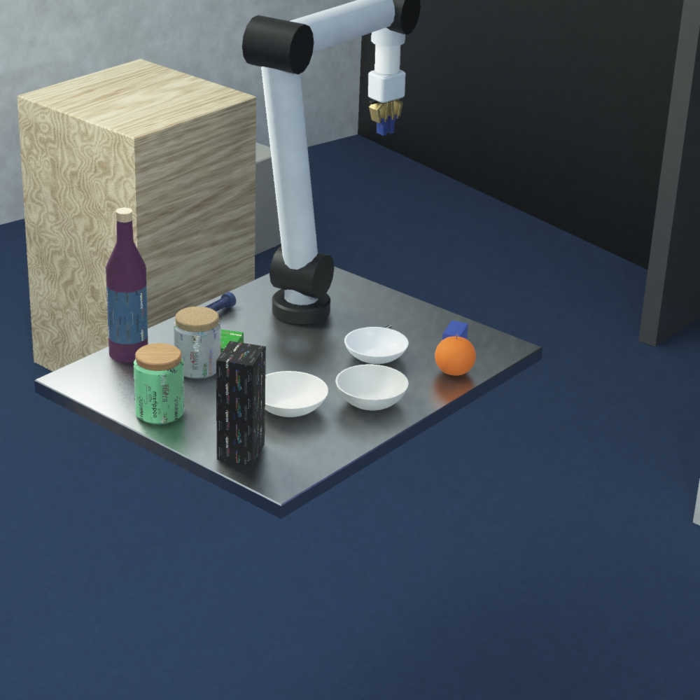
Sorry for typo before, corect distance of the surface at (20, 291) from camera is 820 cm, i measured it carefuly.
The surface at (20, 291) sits 820 cm from the camera.
